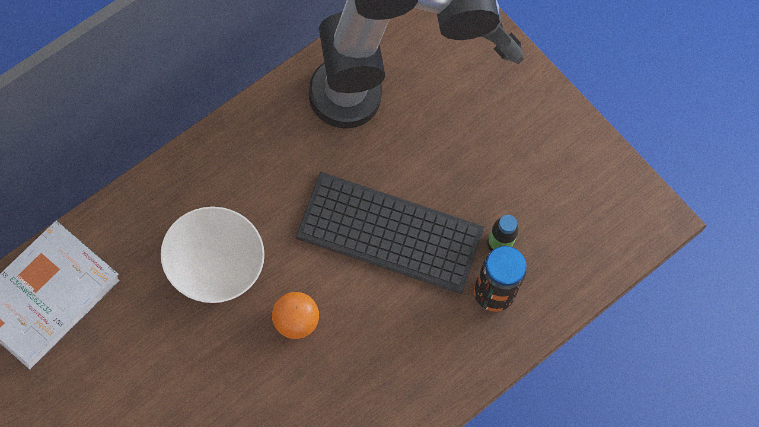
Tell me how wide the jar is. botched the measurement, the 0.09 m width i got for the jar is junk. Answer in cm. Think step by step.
Distance: about 284.9 cm
Endpoints: (480, 269), (519, 287)
Size in pixels = sqrt((519 - 480)^2 + (287 - 269)^2) = 43 px
Focal length: about 1730 px
Physical size = distance * size in pixels / focal length = 284.9 * 43 / 1730 = 7.1 cm
